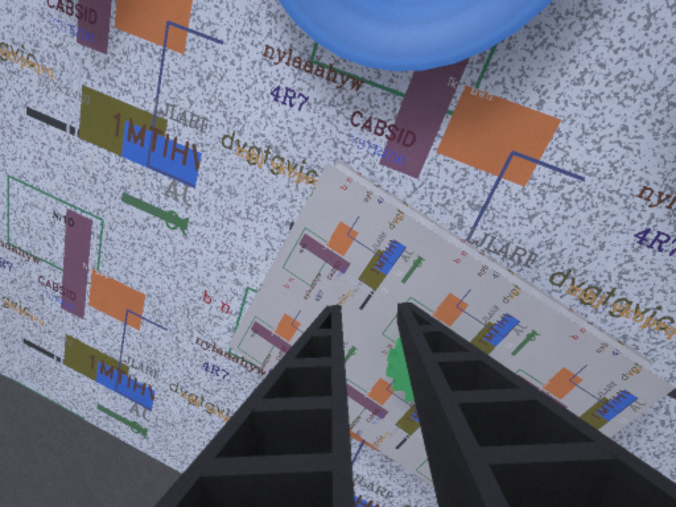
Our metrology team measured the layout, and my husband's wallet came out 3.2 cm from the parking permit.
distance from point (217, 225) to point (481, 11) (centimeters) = 18.5
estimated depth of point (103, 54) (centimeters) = 23.6
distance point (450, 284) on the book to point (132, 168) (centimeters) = 21.3
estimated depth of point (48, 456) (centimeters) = 147.9
